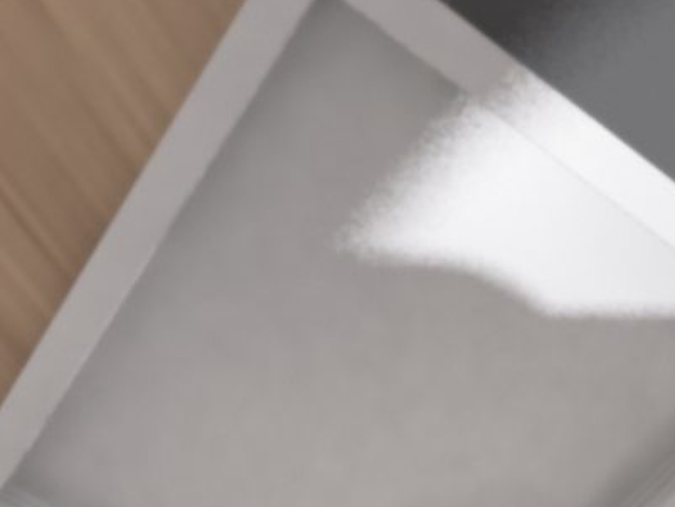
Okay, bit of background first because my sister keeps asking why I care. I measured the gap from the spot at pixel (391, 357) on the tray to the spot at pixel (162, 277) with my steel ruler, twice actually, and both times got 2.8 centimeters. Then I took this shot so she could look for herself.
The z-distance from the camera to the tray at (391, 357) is 8.3 centimeters.
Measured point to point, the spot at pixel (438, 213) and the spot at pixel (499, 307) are 1.3 centimeters apart.
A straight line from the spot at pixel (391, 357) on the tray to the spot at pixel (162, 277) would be 2.8 centimeters long.
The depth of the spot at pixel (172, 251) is 8 centimeters.
